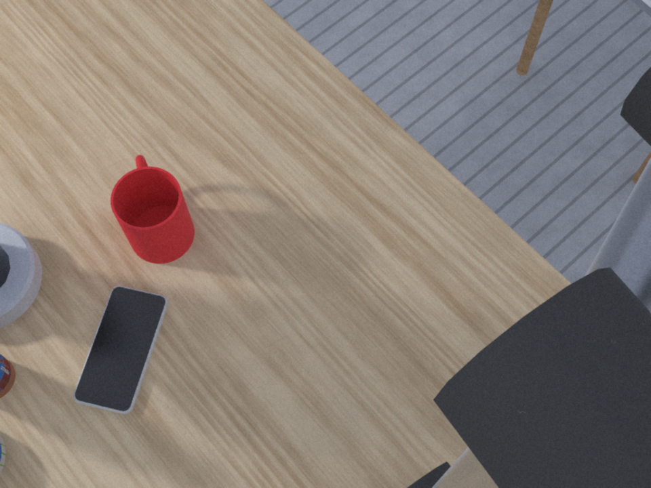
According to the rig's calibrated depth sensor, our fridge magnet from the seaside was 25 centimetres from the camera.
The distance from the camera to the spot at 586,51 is 204 centimetres.
